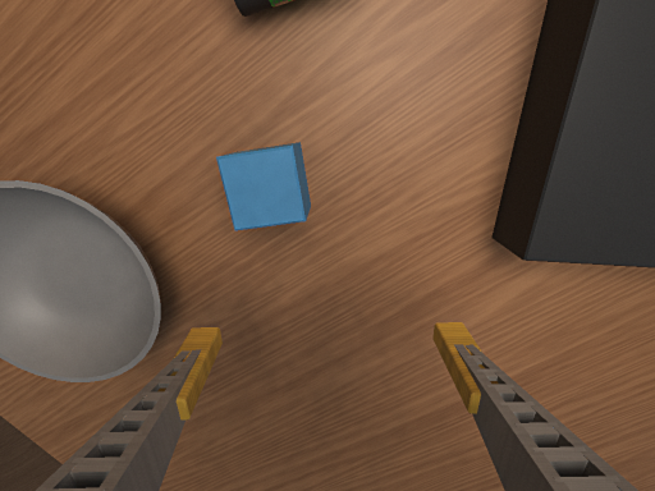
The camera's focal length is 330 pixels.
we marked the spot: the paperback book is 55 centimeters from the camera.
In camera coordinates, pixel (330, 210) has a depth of 16.9 centimeters.
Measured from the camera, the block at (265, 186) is 13.4 centimeters away.
